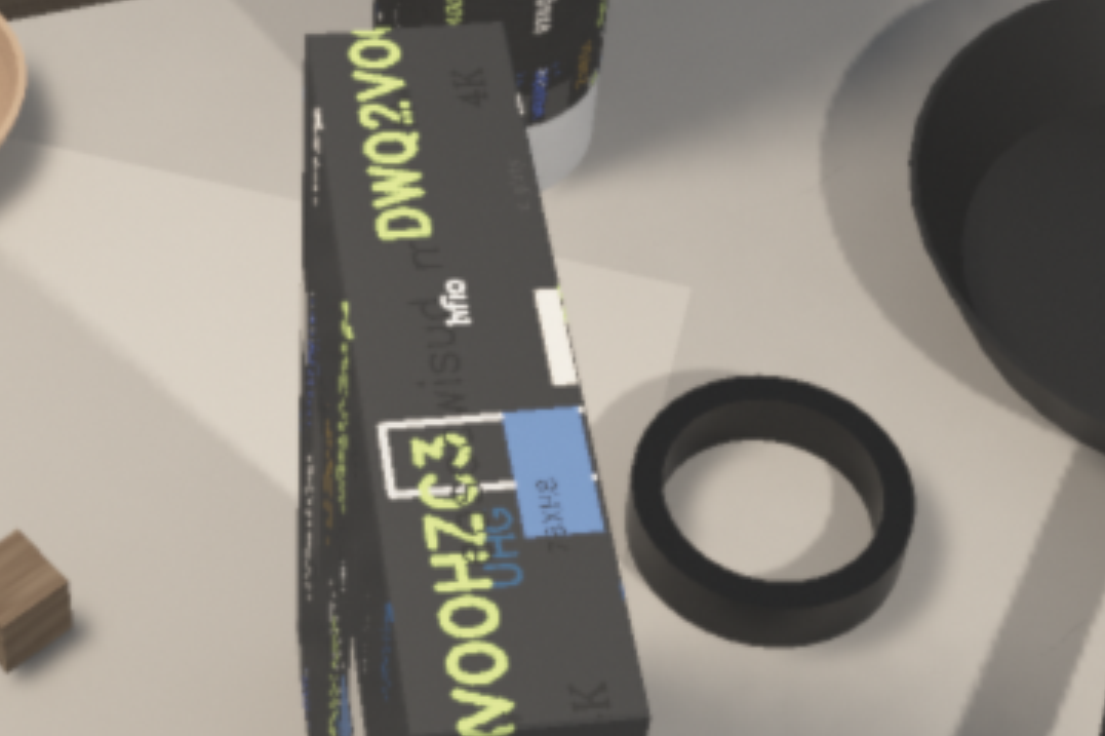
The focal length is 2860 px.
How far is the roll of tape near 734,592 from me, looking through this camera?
952 millimeters
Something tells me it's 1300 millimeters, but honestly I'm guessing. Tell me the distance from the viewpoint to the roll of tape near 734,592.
952 millimeters
